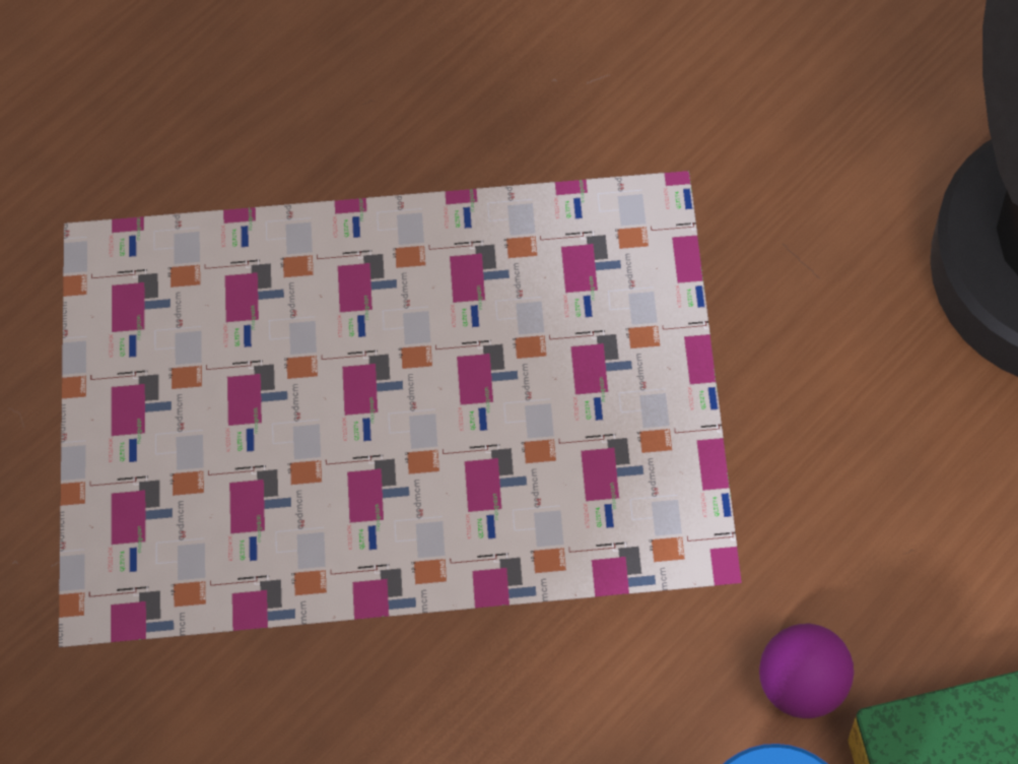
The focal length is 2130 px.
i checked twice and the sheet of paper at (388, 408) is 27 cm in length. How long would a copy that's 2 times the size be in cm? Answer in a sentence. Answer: That comes to 54 cm.
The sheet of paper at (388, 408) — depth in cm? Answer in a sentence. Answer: The scene depth at the sheet of paper at (388, 408) is 88.2 cm.
